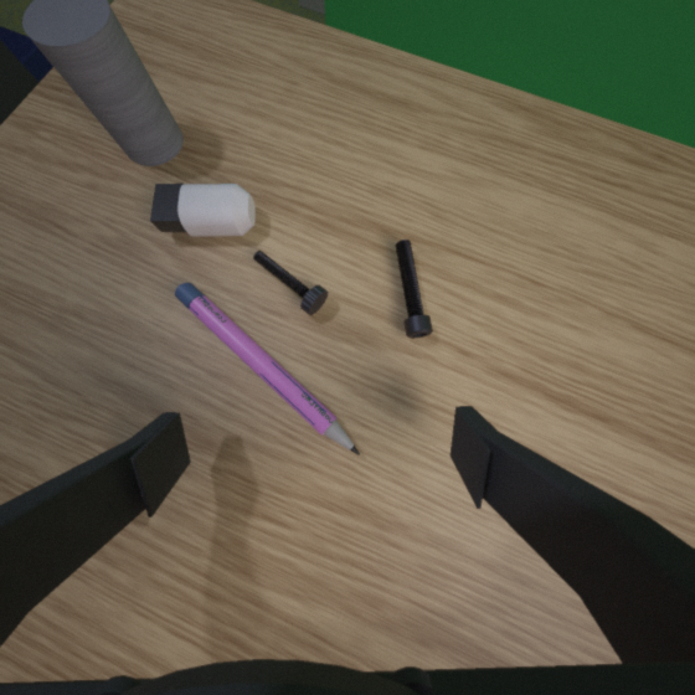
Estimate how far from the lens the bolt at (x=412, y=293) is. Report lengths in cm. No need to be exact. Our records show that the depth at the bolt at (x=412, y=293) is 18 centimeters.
The distance from the camera to the bolt at (x=412, y=293) is 18 centimeters.
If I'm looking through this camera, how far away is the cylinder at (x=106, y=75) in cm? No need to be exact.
The distance from the camera to the cylinder at (x=106, y=75) is 16 centimeters.
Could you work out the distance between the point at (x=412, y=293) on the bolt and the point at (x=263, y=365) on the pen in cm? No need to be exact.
A string stretched from the point at (x=412, y=293) on the bolt to the point at (x=263, y=365) on the pen would measure 10 centimeters.
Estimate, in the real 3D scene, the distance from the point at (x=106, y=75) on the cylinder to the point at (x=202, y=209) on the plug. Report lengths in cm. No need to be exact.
The point at (x=106, y=75) on the cylinder and the point at (x=202, y=209) on the plug are 8 centimeters apart.
